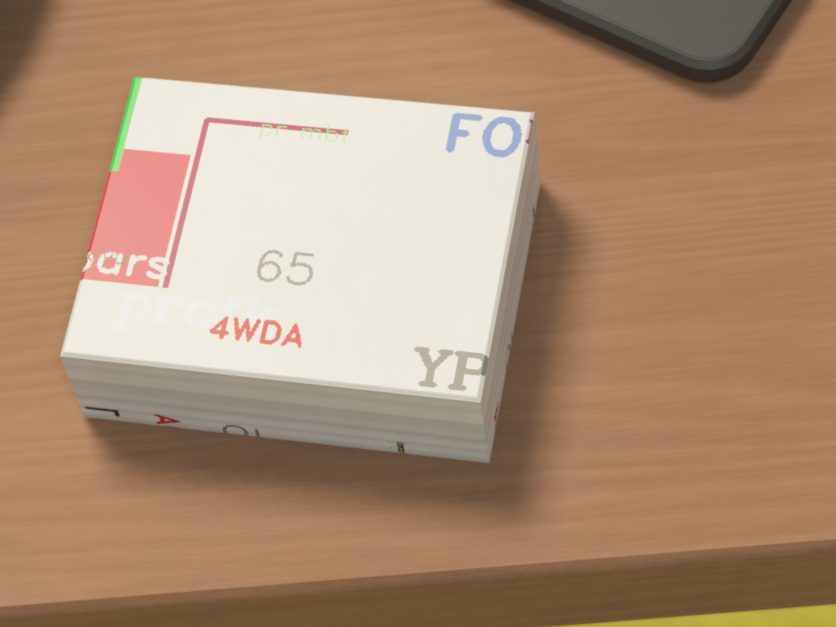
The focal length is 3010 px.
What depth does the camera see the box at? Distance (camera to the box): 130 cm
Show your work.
Distance from the camera ≈ 130.0 cm (from the question)
So the depth is 130.0 cm.
